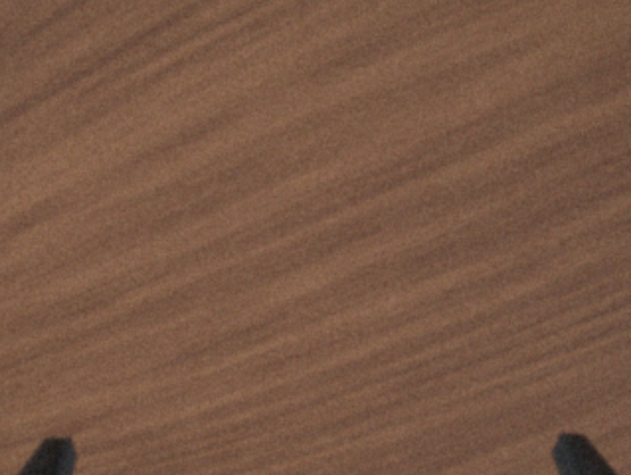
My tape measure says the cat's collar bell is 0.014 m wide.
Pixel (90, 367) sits 0.228 m from the camera.
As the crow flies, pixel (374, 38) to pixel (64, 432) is 0.196 m.
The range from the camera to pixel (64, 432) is 0.246 m.
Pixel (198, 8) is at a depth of 0.166 m.
